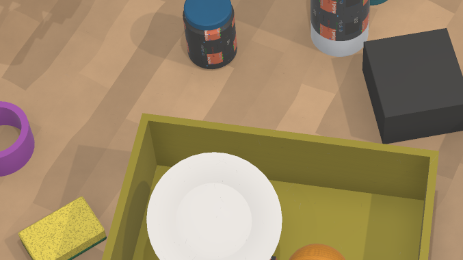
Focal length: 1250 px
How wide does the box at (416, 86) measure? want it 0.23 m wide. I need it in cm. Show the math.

Distance from the camera ≈ 177.3 cm
Endpoints: (368, 93), (462, 77)
Size in pixels = √((462 − 368)² + (93 − 77)²) = 95 px
Physical size = distance from the camera × size in pixels / focal length = 177.3 × 95 / 1250 = 13.5 cm
